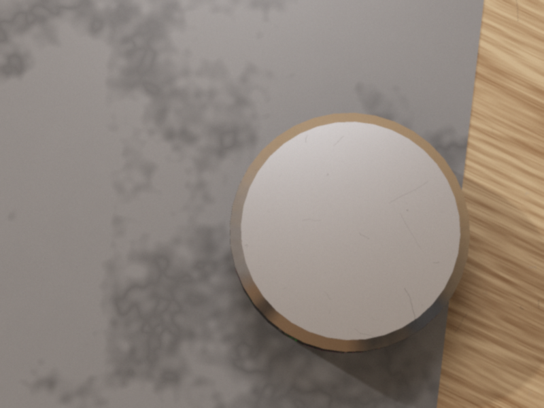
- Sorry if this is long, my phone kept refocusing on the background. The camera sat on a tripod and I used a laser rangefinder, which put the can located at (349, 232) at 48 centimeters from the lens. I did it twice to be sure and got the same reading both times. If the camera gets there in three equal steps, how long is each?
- 16 centimeters
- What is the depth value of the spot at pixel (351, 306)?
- 48 centimeters
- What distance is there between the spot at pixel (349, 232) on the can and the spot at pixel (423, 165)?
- 4 centimeters
